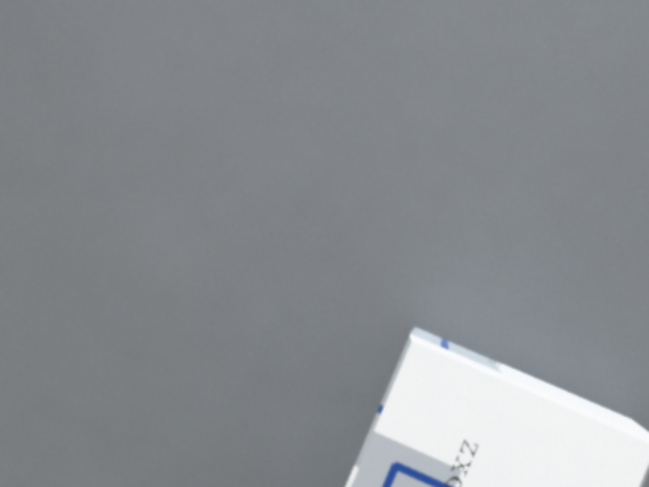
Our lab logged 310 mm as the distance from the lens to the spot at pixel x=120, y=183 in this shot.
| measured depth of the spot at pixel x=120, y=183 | 310 mm. |
